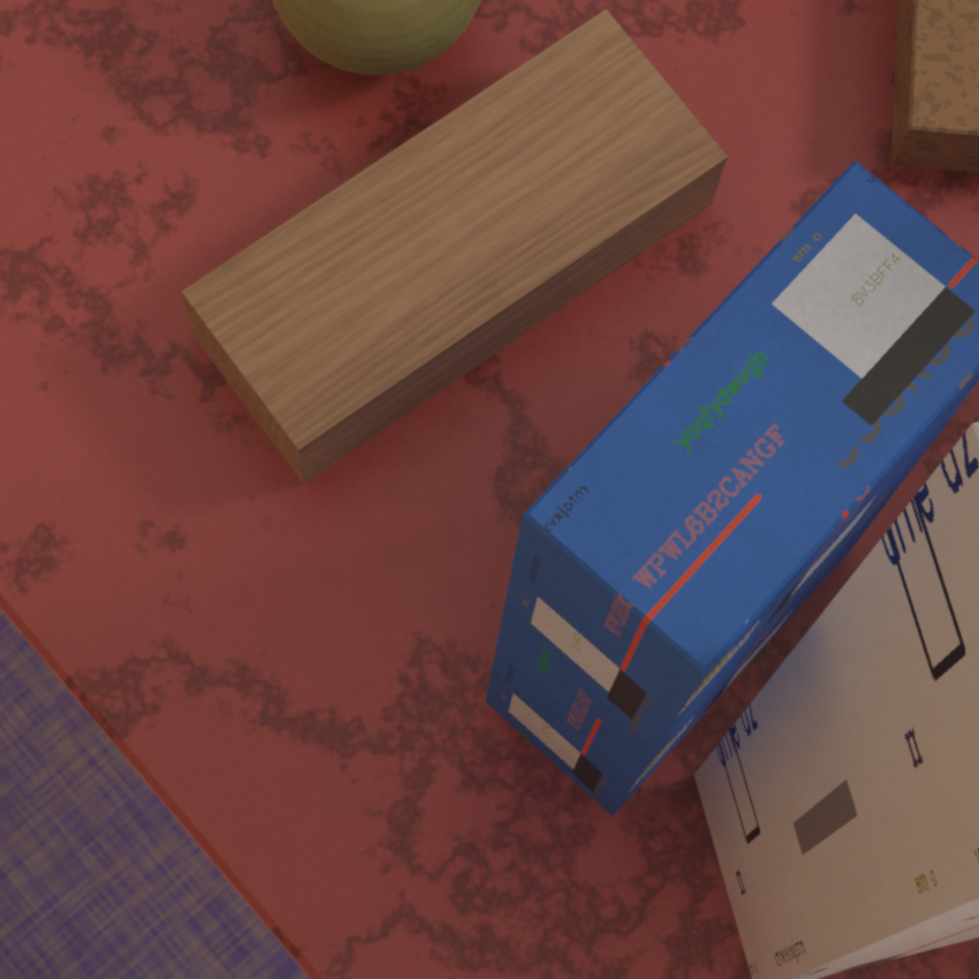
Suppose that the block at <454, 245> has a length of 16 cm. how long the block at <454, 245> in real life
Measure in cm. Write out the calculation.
Actual size = 16.0 cm (from the question)
There's nothing to calculate: the length is 16.0 cm.
